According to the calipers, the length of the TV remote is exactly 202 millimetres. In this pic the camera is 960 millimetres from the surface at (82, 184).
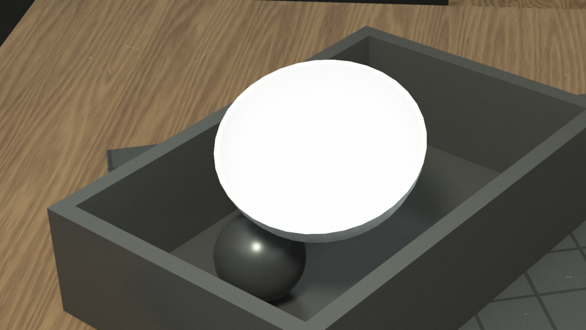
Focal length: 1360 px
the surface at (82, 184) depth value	960 millimetres
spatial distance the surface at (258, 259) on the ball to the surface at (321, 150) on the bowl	86 millimetres
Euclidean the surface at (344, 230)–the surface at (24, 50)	483 millimetres
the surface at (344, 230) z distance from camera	755 millimetres
